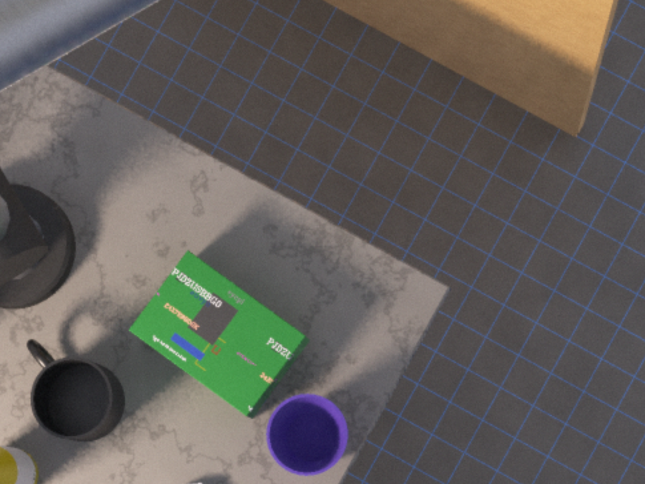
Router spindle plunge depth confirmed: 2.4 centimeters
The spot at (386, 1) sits 277 centimeters from the camera.
